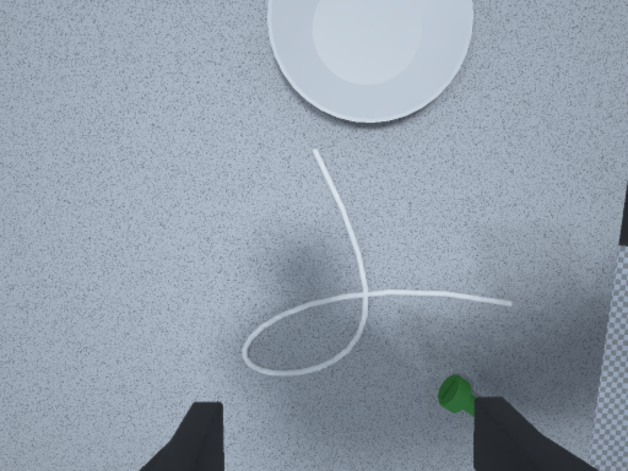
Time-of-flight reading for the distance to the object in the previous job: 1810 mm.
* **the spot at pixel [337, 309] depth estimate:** 347 mm
